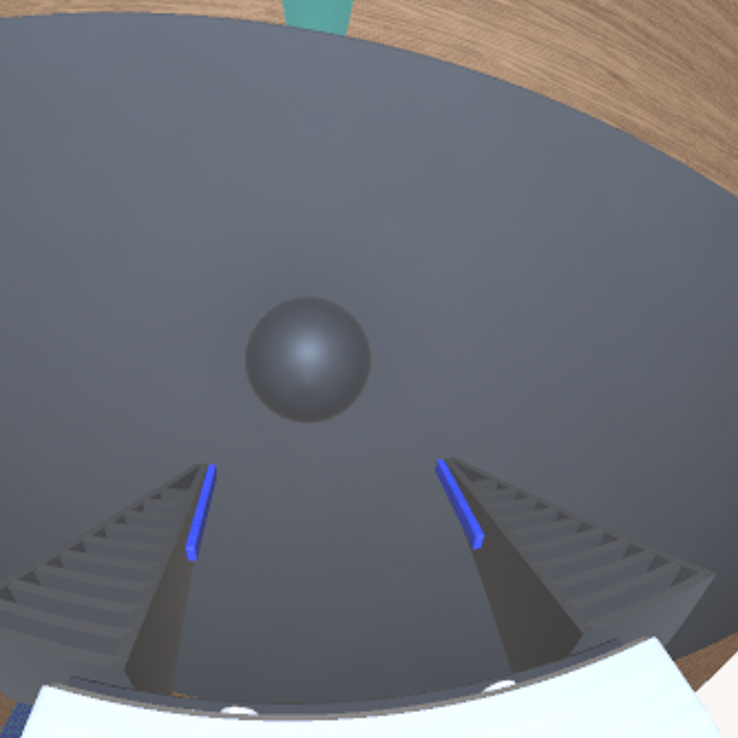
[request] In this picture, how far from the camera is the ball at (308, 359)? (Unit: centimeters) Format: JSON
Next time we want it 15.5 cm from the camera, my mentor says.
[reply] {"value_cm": 16.9}
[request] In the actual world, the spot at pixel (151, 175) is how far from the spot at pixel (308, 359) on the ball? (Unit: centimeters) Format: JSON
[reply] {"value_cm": 12}
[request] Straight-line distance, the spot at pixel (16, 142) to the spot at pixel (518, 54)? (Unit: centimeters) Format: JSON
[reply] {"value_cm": 94.3}
